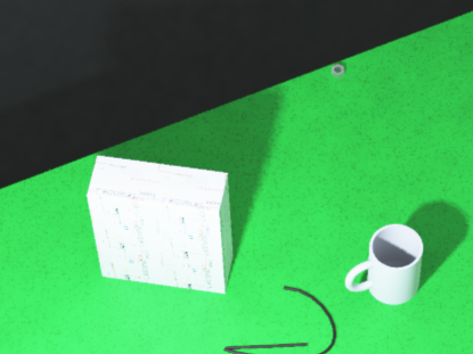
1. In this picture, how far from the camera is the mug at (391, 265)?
2.47 m
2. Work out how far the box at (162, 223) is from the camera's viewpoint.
2.32 m
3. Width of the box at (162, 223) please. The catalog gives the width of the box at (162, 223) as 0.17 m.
0.17 m
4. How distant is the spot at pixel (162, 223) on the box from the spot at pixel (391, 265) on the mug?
0.32 m
